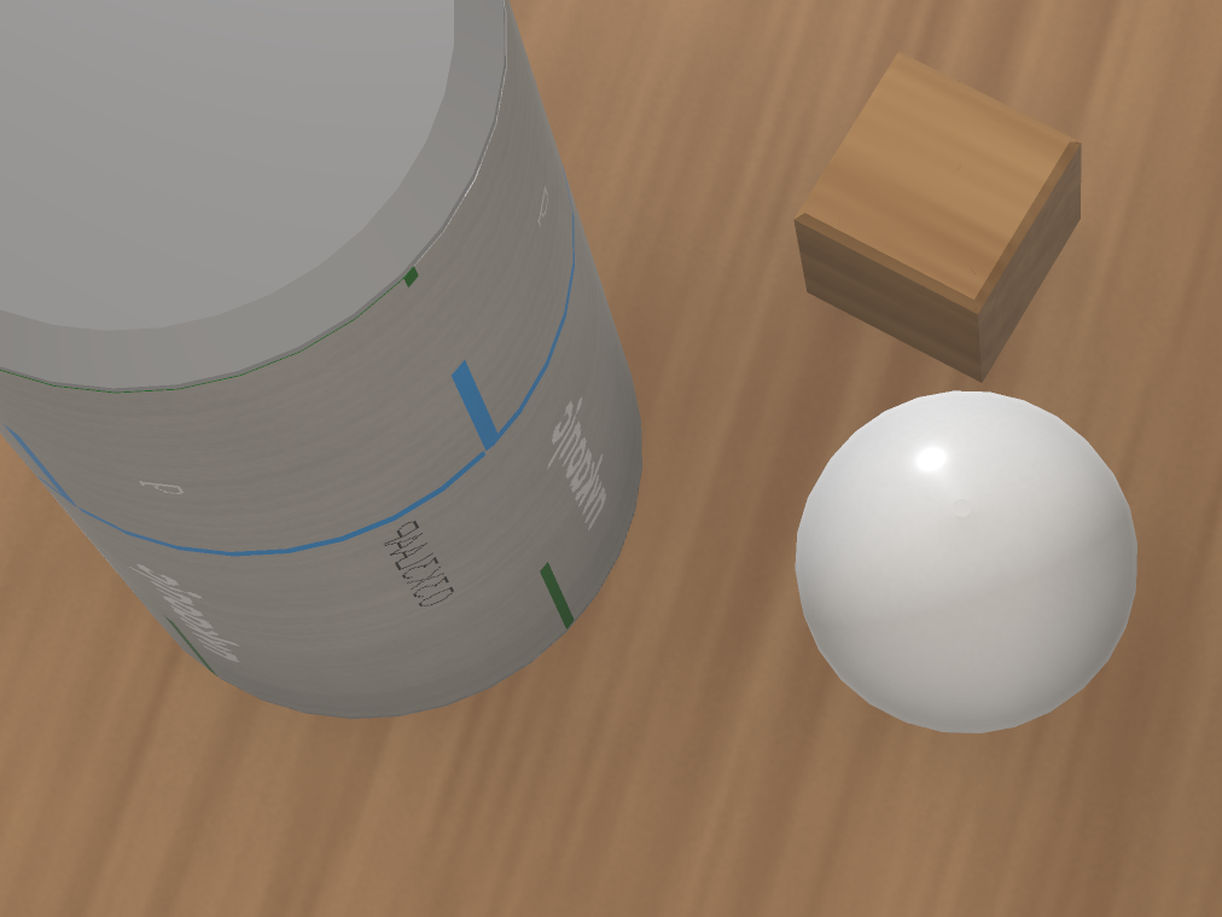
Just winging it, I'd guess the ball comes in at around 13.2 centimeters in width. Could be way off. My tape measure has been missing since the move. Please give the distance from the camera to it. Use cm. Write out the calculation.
True span ~ 3.9 cm
Endpoints: (796, 562), (1136, 562)
Span in the image = 1136 - 796 = 340 px
Focal length ~ 3550 px
Depth = focal length * true span / span in the image = 3550 * 3.9 / 340 = 40.7 cm
